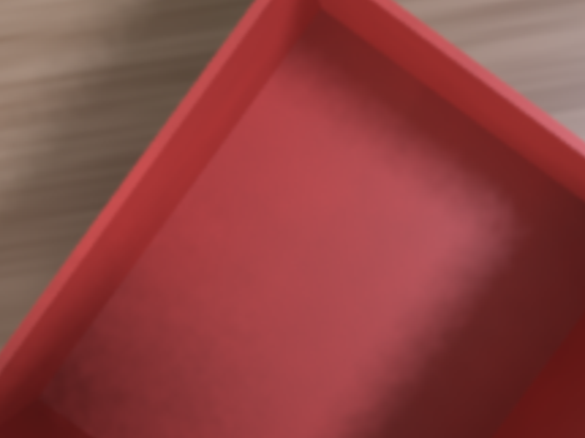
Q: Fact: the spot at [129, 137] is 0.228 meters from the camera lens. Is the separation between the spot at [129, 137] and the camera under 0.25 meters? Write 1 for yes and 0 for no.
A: 1
